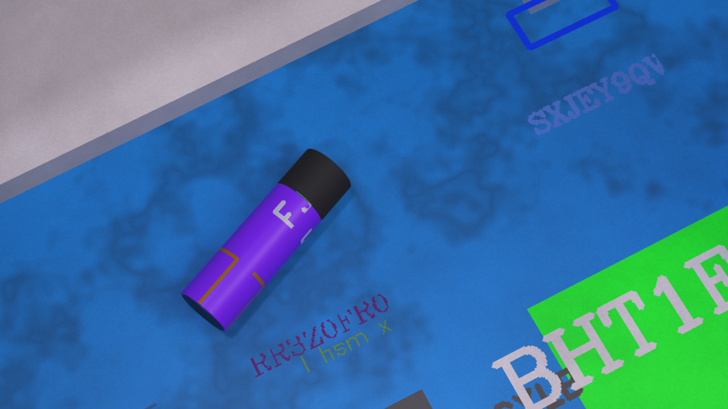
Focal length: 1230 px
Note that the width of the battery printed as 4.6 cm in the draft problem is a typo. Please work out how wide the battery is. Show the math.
Depth ≈ 43.2 cm
Endpoints: (245, 220), (289, 257)
Size in the image = sqrt((289 - 245)^2 + (257 - 220)^2) = 57 px
True size = depth * size in the image / focal length = 43.2 * 57 / 1230 = 2.0 cm
